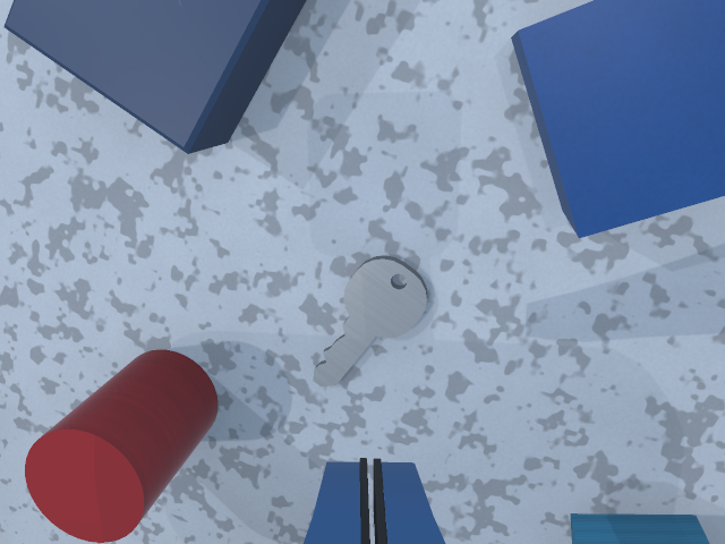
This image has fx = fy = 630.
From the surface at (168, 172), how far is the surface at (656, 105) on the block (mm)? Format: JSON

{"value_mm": 113}

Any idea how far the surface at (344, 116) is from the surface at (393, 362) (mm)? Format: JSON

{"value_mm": 64}

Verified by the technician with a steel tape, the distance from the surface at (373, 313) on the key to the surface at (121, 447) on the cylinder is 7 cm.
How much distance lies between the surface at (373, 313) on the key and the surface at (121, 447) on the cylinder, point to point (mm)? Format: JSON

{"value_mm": 70}

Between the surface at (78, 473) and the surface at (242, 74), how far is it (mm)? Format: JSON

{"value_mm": 101}

